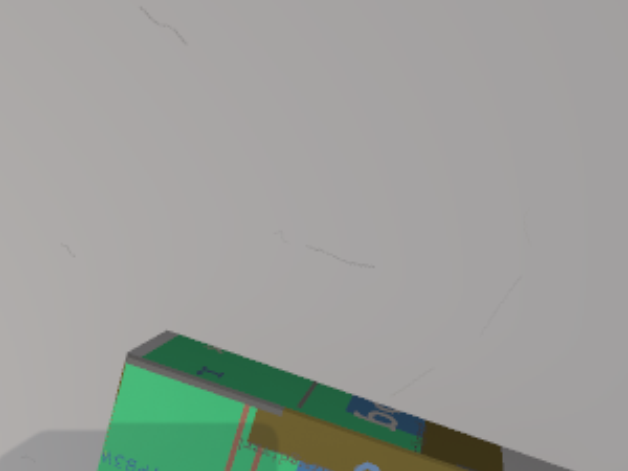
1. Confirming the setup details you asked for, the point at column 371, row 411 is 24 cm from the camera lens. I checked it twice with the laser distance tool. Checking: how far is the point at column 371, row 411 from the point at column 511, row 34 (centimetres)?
15
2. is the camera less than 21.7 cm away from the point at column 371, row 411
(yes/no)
no
